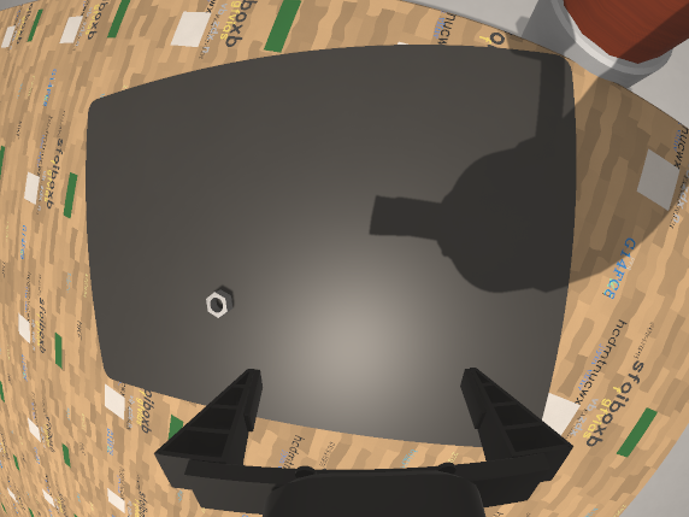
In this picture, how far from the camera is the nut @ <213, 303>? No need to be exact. Estimated at 0.26 m.
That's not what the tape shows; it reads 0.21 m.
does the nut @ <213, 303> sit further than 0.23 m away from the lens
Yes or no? No
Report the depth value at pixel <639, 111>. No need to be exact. Depth: 0.15 m.
